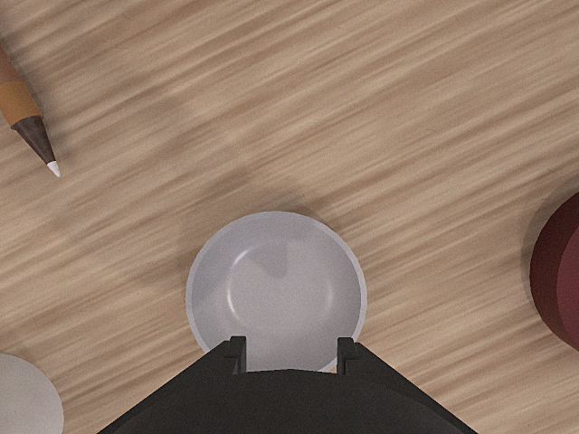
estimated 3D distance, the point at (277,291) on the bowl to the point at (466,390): 0.12 m.
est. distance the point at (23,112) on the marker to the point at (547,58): 0.26 m.
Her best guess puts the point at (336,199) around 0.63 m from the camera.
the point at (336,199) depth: 0.23 m.
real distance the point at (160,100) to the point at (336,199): 0.1 m.
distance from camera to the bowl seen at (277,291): 0.23 m.
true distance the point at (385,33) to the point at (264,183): 0.1 m.
